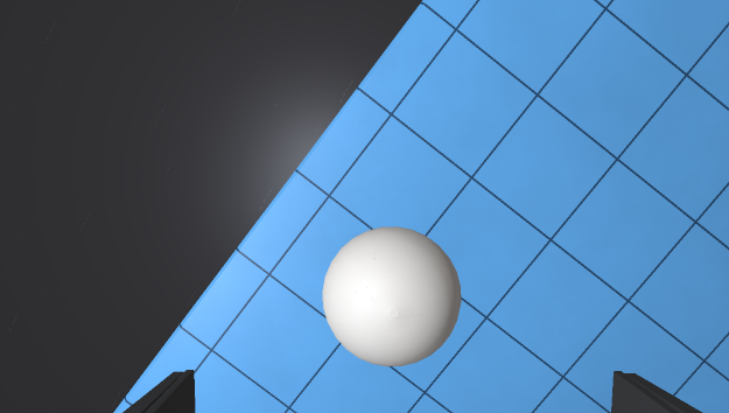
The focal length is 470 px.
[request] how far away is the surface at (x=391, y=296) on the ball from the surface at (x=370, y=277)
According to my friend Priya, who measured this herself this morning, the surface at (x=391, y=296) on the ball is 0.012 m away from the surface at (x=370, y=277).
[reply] 0.012 m.
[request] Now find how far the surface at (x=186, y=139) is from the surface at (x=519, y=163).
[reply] 1.012 m.
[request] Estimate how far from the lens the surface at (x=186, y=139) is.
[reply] 1.116 m.
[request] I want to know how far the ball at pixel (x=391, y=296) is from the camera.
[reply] 0.188 m.
